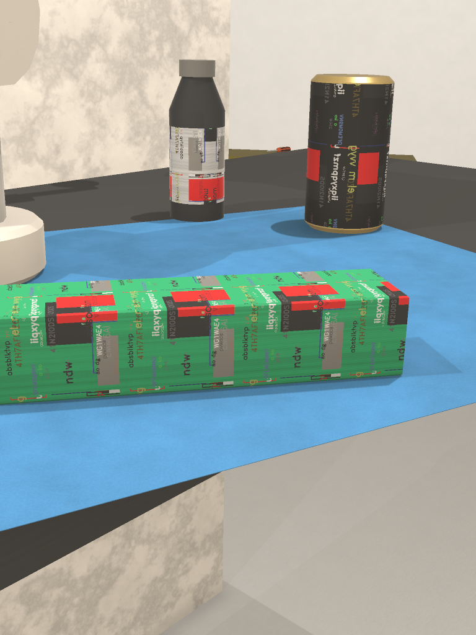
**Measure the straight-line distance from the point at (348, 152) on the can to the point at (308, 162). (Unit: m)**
0.041 metres.

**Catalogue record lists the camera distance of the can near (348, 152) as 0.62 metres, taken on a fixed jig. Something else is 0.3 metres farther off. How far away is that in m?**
0.92 metres.

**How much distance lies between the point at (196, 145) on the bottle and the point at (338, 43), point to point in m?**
2.352 metres.

